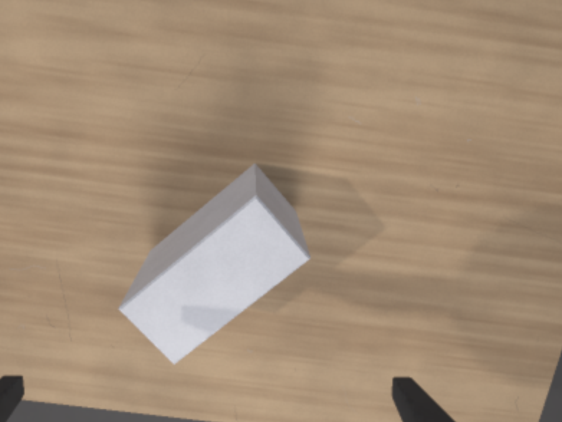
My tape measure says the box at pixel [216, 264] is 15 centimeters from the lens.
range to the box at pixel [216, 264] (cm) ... 15
